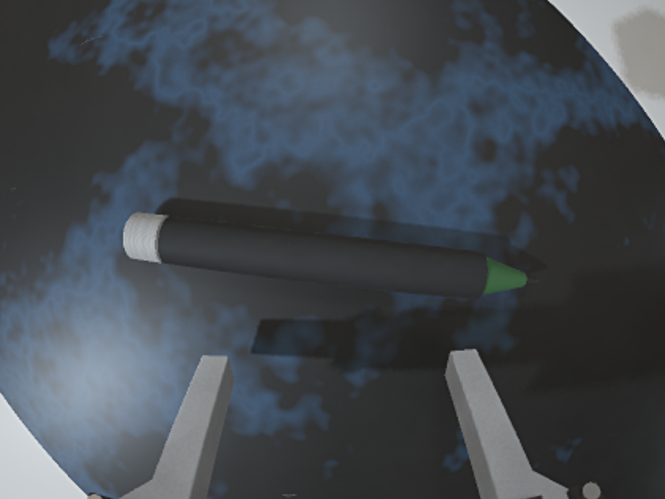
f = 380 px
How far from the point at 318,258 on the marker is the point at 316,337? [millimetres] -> about 31 millimetres
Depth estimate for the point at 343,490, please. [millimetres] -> about 124 millimetres
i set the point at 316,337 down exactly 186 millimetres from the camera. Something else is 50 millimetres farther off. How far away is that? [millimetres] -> 236 millimetres
